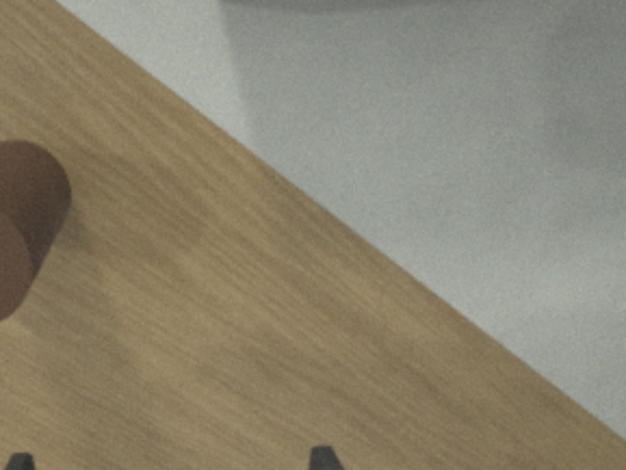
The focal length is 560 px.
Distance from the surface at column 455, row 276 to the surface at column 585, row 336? ~5.7 centimetres
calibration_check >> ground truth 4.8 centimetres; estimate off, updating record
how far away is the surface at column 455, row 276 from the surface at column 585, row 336 4.8 centimetres
